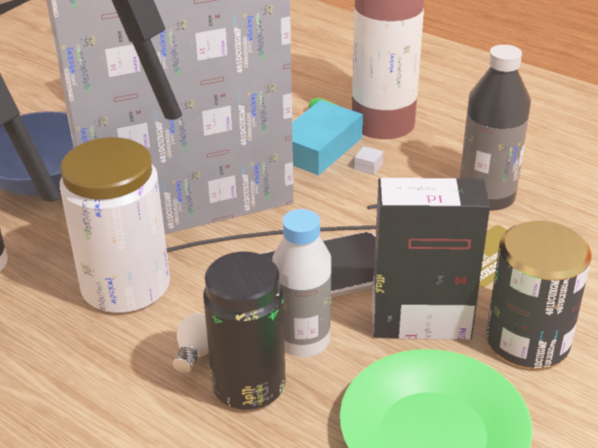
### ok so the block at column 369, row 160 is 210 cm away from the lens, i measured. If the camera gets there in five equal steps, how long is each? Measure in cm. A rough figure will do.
That comes to 42 cm.

